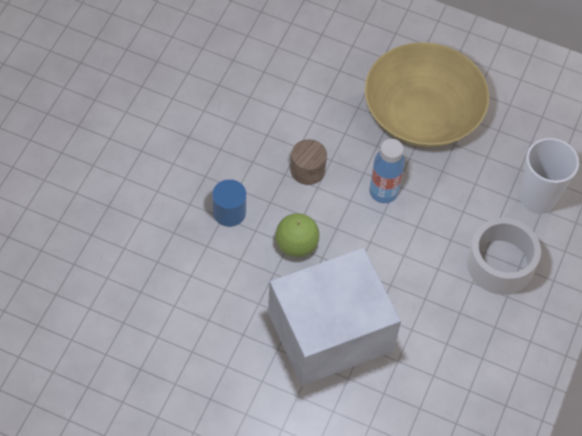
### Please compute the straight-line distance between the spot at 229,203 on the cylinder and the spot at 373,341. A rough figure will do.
1 ft

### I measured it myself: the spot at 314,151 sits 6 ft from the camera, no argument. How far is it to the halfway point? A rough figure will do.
3 ft

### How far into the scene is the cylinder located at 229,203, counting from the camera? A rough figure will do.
6 ft

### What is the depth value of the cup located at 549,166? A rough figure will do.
6 ft

